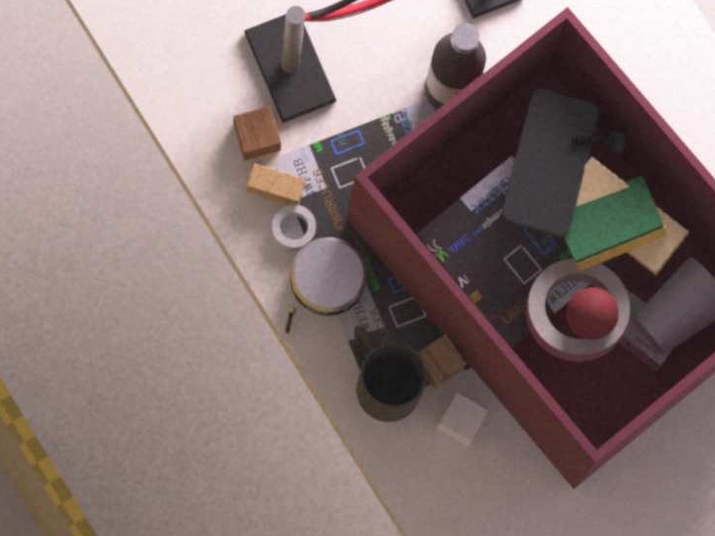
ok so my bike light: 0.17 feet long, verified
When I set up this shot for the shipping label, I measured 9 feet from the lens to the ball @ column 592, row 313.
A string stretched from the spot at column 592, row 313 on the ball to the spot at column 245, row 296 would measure 2 feet.
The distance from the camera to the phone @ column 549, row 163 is 9 feet.
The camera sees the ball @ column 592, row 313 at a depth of 9 feet.
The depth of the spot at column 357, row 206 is 9 feet.
